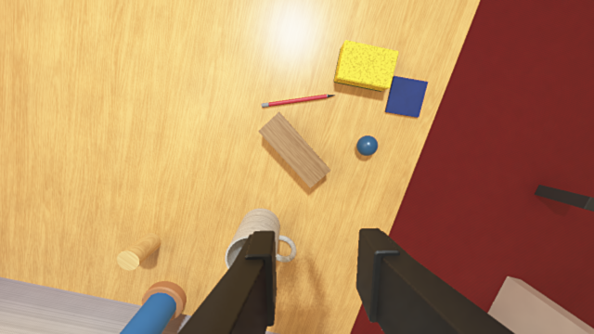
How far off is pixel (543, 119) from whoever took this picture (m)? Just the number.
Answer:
1.185
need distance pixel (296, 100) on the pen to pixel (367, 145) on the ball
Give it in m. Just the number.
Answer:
0.156
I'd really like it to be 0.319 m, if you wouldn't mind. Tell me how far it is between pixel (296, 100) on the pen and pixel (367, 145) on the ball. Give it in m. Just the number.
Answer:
0.156
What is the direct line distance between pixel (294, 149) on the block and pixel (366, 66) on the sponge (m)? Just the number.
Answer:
0.188
